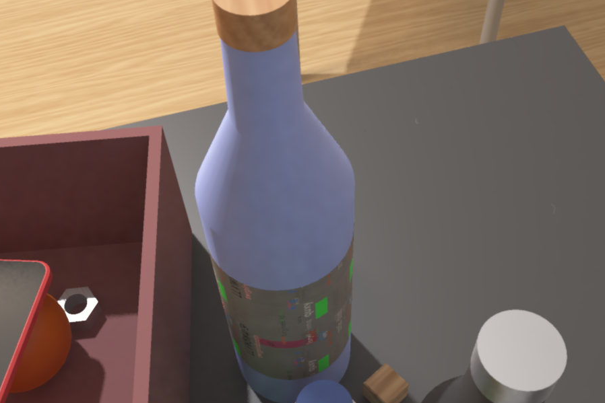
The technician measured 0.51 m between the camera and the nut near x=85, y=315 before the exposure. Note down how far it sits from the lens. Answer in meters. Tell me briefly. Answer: The camera is 0.51 m from the nut near x=85, y=315.
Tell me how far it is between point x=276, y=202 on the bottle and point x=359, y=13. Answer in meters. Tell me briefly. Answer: It comes to 1.47 m.
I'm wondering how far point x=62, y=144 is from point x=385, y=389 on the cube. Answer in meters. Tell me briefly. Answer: Straight line: 0.25 m.
